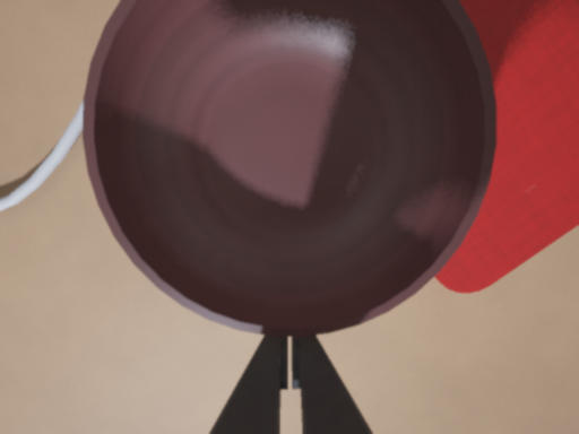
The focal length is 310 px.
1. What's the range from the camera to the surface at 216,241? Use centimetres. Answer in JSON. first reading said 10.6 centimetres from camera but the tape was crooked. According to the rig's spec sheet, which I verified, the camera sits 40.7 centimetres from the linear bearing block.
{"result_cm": 11}
